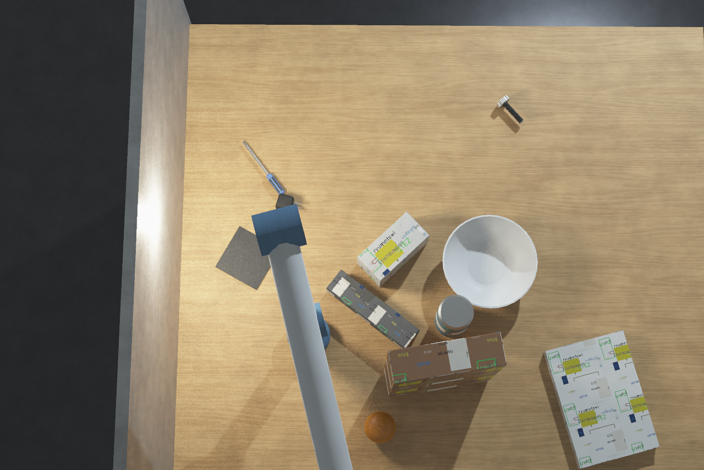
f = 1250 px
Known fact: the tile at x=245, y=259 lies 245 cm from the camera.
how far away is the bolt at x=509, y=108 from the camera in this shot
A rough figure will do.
250 cm.

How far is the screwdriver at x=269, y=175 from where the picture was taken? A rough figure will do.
247 cm.

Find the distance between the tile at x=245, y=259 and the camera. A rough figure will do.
245 cm.

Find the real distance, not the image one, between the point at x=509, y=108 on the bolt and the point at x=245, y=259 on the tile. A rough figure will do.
61 cm.

